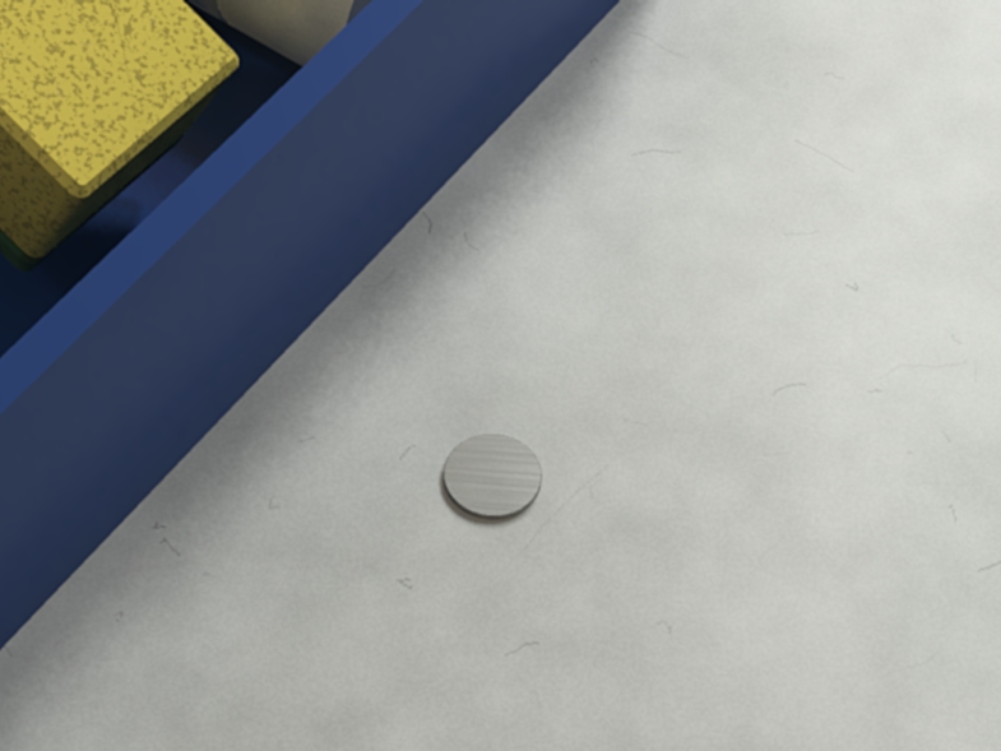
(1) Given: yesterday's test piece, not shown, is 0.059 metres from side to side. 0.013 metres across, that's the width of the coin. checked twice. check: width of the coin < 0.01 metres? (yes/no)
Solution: no
